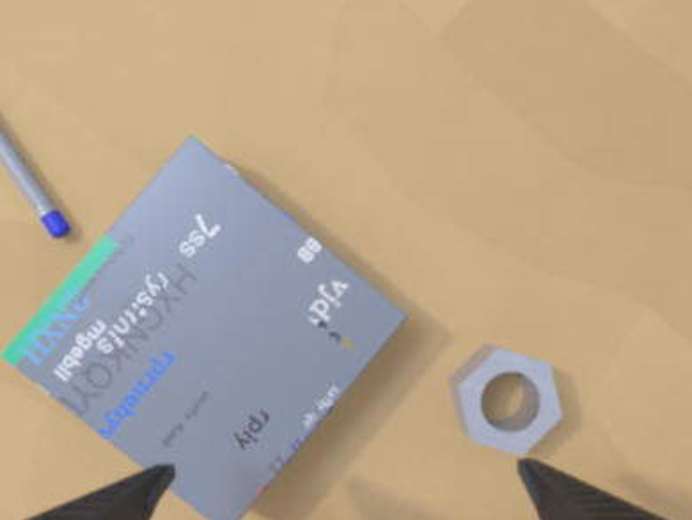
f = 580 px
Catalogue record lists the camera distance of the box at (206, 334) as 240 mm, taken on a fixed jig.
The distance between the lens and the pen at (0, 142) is 264 mm.
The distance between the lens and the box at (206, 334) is 240 mm.
